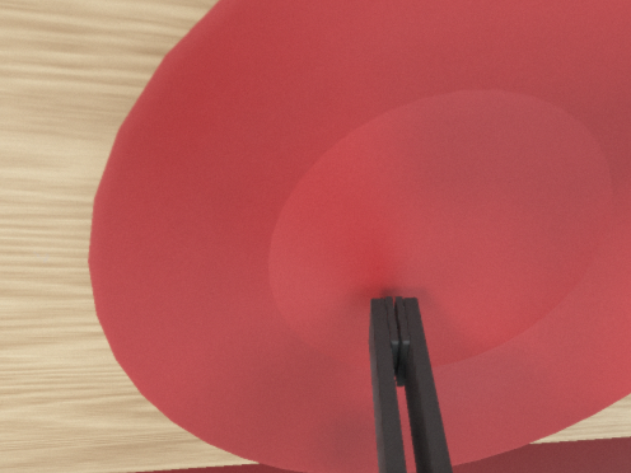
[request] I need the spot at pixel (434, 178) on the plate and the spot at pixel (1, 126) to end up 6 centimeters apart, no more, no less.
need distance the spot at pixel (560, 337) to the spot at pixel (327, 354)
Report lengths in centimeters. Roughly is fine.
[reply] 9 centimeters
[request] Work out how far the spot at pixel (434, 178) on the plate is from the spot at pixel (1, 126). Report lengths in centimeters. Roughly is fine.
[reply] 11 centimeters
